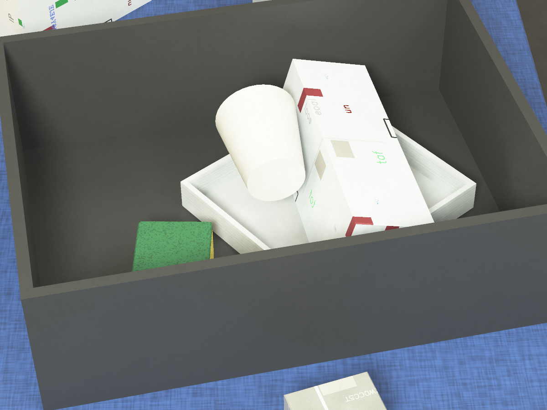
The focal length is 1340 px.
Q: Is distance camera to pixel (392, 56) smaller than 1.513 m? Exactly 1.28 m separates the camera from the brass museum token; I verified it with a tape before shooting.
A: yep
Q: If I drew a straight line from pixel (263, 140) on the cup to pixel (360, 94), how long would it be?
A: around 0.11 m
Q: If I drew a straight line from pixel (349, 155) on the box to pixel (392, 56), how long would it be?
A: around 0.189 m
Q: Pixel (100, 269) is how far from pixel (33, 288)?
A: around 0.176 m
